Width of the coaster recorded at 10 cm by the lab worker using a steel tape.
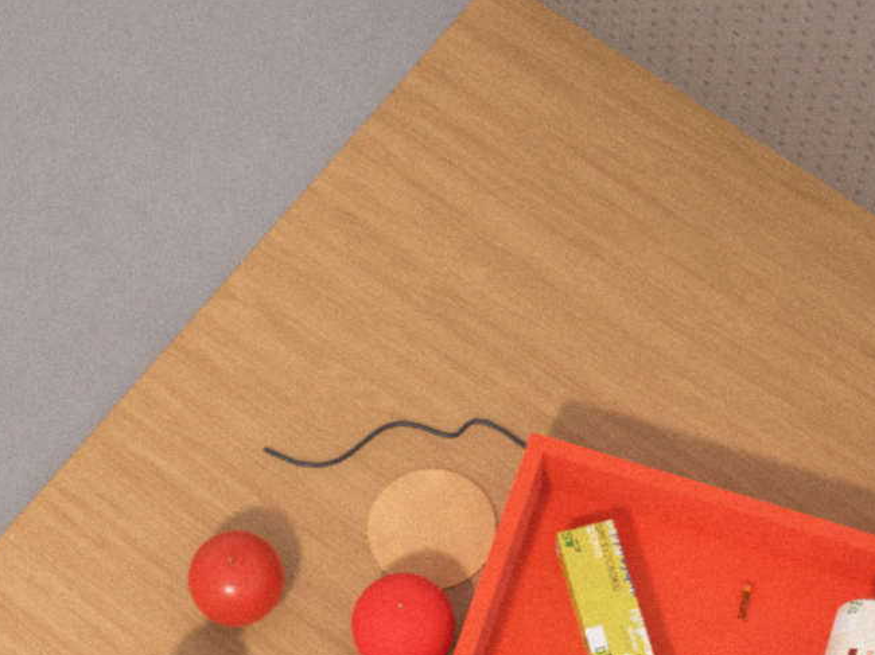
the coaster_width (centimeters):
10
